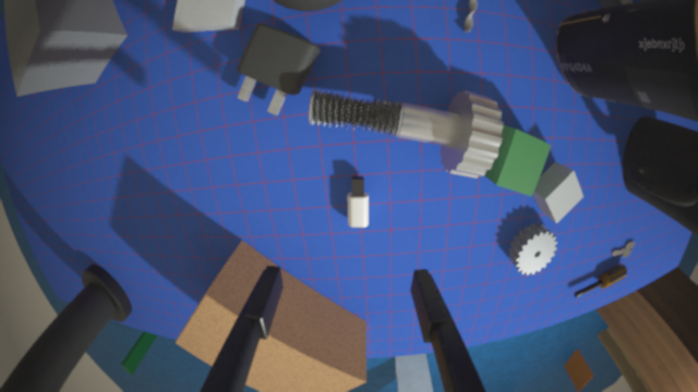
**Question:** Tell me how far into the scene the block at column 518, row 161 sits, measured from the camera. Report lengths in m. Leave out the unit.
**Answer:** 0.14

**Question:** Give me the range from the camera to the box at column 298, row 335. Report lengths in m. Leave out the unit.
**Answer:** 0.166

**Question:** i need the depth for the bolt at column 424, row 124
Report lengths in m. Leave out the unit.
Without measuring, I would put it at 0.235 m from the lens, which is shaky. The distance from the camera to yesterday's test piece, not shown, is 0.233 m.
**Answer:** 0.13

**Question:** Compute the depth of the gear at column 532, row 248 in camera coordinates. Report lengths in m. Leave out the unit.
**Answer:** 0.178

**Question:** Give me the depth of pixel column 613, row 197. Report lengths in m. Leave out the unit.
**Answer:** 0.173

